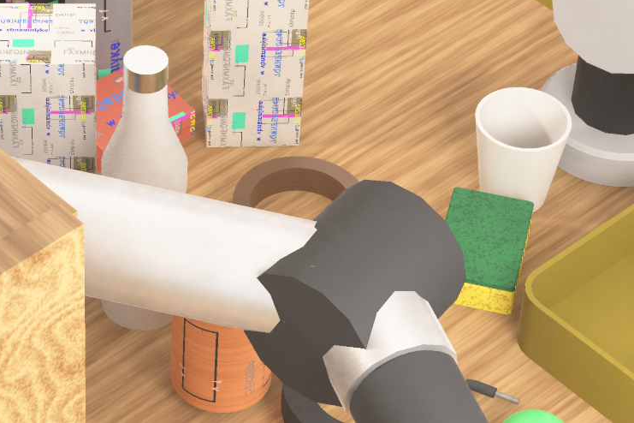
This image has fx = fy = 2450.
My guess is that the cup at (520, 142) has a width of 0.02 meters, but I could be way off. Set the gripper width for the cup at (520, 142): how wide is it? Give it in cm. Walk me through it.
Depth ≈ 181.9 cm
Edge pixels: (476, 129), (558, 159)
Apparent size = √((558 − 476)² + (159 − 129)²) = 87 px
Physical size = depth × apparent size ÷ focal length = 181.9 × 87 ÷ 2450 = 6.5 cm
